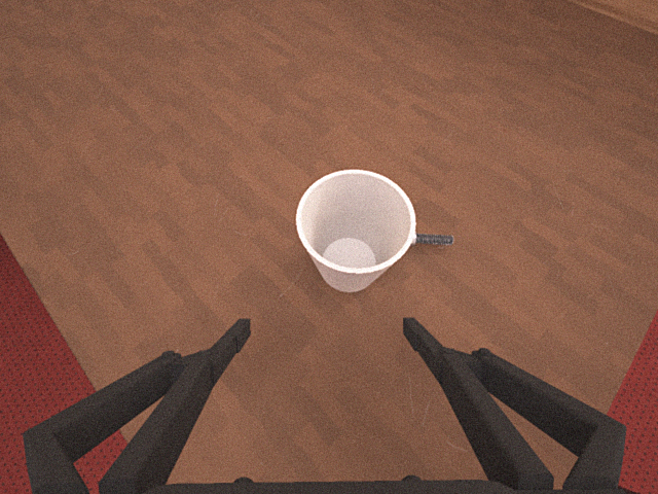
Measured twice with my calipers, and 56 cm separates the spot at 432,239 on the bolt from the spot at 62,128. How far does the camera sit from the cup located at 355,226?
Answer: 32.1 cm.
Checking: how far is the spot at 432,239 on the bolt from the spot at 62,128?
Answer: 56 cm.
